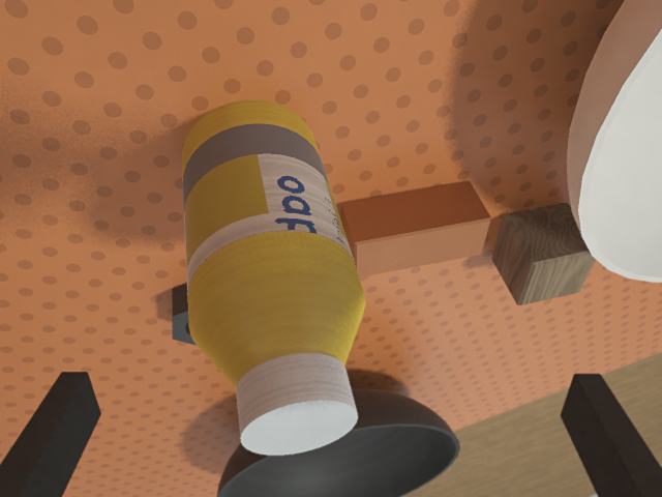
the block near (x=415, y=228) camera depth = 0.221 metres
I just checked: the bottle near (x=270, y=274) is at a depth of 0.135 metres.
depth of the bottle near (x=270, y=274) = 0.135 metres
